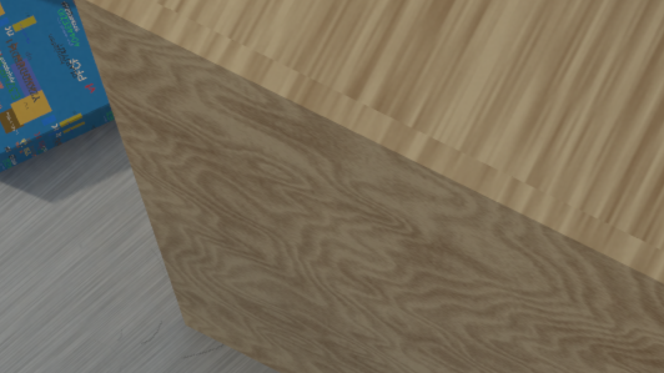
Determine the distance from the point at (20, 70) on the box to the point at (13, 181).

5.7 centimetres

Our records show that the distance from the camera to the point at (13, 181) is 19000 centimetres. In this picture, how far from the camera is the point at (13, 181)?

19000 centimetres can't be right. It looks like about 133.1 centimetres.

